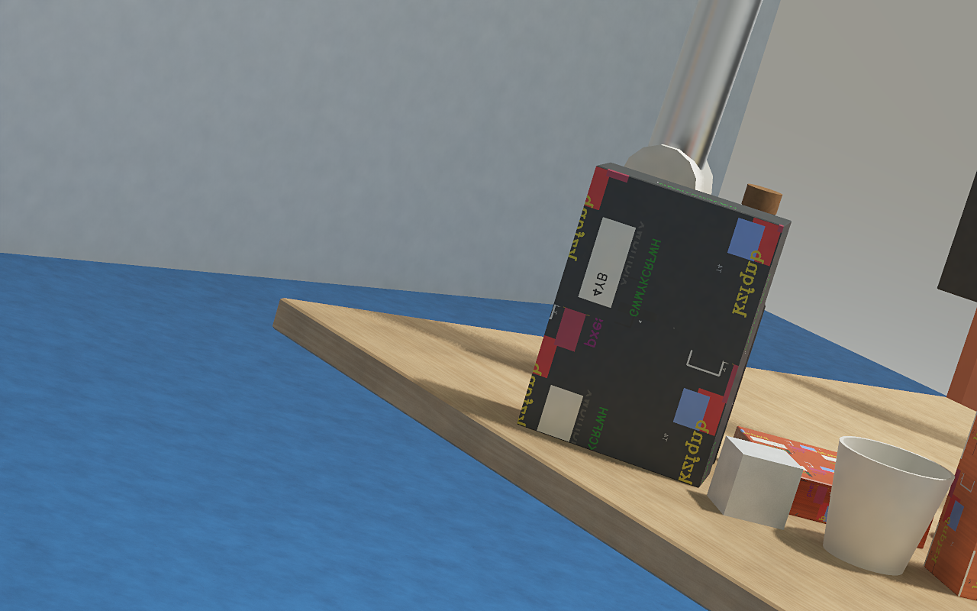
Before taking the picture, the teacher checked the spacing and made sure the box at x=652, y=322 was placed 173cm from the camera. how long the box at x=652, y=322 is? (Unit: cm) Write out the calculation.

Distance from the camera = 173.0 cm (as stated)
Opposite edges: (608, 456), (695, 189)
Size in the image = sqrt((695 - 608)^2 + (456 - 189)^2) = 281 px
Focal length ≈ 2200 px
Actual size = distance from the camera * size in the image / focal length = 173.0 * 281 / 2200 = 22.1 cm
